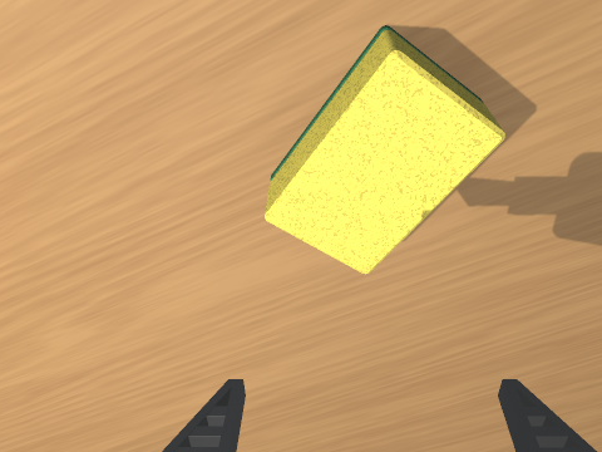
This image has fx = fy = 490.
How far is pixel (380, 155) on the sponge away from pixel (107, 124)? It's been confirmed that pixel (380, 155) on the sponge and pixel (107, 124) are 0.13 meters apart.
0.13 meters.
